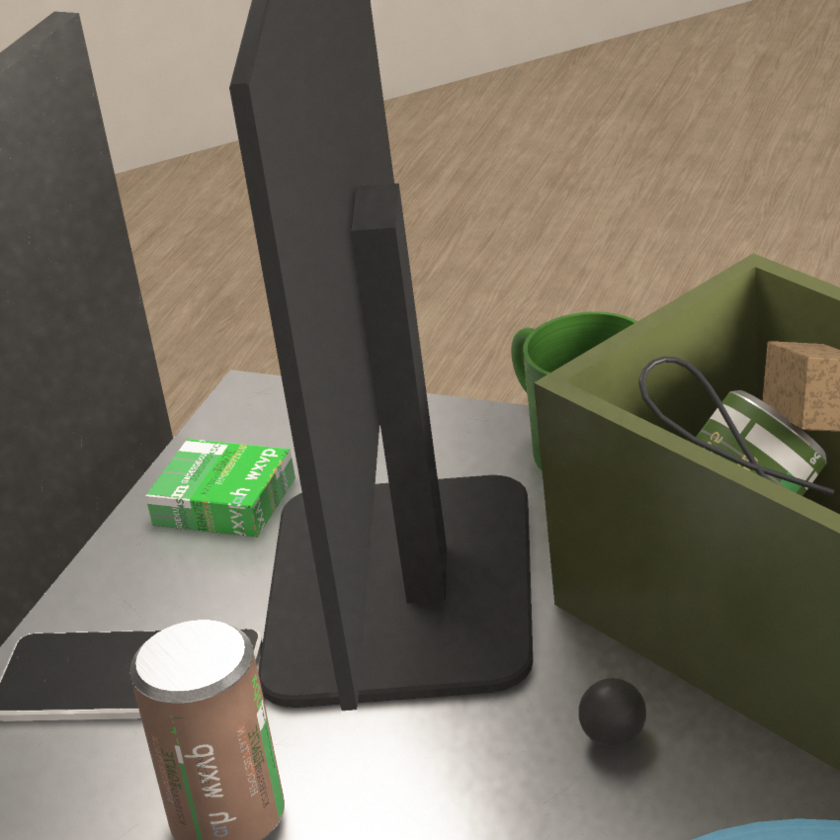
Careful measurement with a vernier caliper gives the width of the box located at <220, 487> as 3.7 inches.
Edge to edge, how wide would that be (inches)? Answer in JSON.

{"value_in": 3.7}

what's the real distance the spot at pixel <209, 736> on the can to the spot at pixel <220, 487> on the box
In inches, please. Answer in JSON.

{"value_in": 14}

